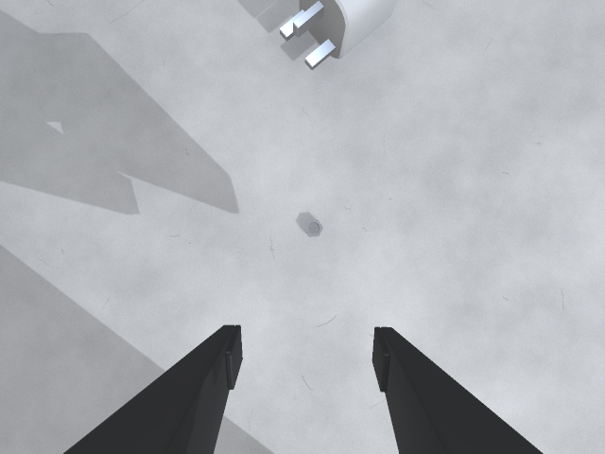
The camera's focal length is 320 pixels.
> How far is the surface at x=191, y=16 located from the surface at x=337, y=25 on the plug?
3.7 inches
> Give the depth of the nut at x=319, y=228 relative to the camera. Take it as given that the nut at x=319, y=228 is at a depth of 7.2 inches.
7.2 inches
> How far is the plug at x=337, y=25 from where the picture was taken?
6.3 inches
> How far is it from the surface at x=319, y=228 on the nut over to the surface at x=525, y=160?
5.1 inches
